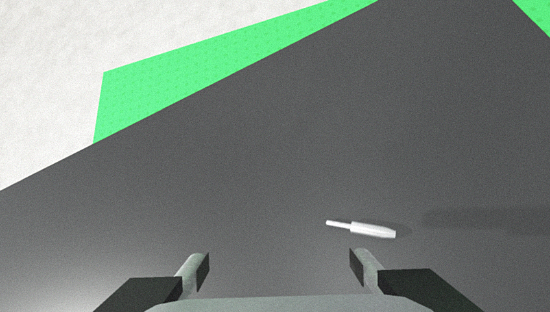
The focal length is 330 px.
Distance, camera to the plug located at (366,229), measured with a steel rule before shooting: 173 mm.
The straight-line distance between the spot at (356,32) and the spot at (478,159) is 115 mm.
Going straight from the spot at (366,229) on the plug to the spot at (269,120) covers 96 mm.
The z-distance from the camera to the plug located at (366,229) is 173 mm.
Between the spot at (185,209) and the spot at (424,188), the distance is 148 mm.
